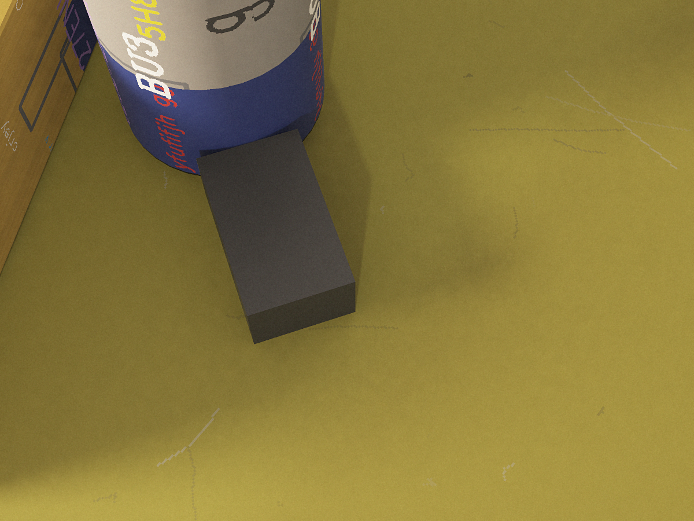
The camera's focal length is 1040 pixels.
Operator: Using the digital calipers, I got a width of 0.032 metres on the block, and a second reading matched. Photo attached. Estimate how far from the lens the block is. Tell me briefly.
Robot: Depth: 0.298 metres.
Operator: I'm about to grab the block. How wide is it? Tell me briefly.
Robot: I'll go with the given 0.032 metres.
